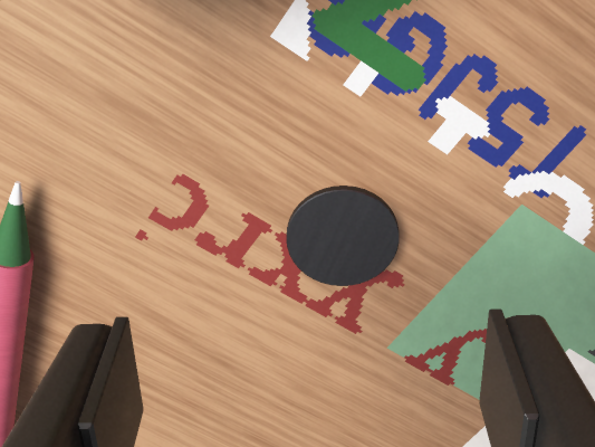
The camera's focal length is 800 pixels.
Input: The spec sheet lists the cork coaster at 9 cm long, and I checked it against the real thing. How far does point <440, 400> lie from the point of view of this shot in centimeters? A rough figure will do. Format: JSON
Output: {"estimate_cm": 18}
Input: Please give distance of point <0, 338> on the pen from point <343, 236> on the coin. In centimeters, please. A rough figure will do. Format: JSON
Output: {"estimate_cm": 7}
